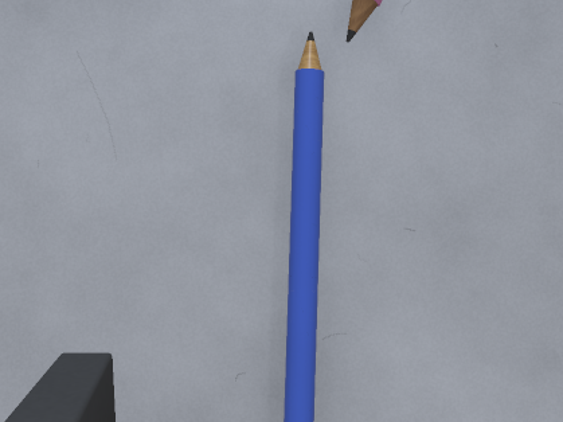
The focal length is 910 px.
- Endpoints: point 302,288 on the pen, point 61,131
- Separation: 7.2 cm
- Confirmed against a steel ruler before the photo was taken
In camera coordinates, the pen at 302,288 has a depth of 21.7 cm.
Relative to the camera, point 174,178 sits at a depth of 22.6 cm.
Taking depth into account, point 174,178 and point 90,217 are 2.3 cm apart.
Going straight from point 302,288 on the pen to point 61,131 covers 7.2 cm.
